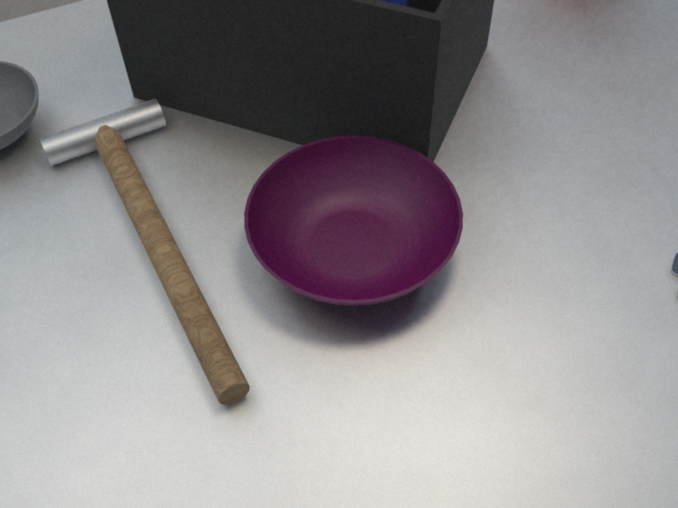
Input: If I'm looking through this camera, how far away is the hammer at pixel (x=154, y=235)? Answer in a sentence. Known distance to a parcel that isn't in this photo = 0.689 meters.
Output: In camera coordinates, the hammer at pixel (x=154, y=235) has a depth of 0.668 meters.
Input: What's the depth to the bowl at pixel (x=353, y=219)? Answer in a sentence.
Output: The camera is separated from the bowl at pixel (x=353, y=219) by 0.702 meters.
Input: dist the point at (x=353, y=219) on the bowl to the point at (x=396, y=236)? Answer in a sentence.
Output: The 3D distance between the point at (x=353, y=219) on the bowl and the point at (x=396, y=236) comes to 0.04 meters.
